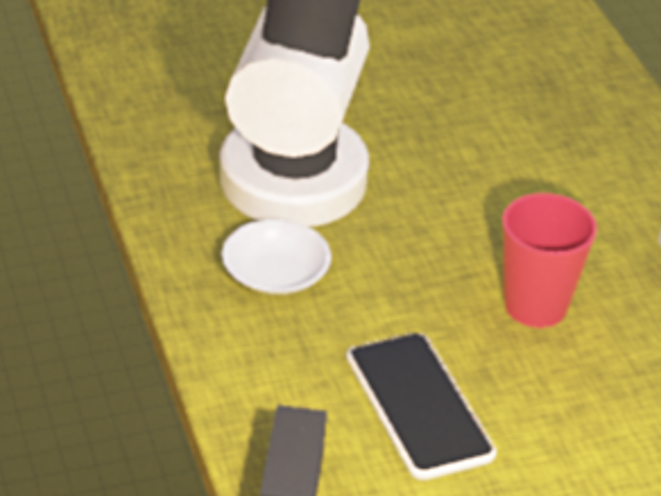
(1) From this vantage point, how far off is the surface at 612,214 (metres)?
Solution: 1.72 metres.
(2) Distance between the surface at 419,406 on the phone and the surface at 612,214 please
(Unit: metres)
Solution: 0.31 metres.
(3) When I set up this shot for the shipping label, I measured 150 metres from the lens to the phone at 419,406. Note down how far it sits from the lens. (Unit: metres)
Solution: 150 metres can't be right. It looks like about 1.51 metres.
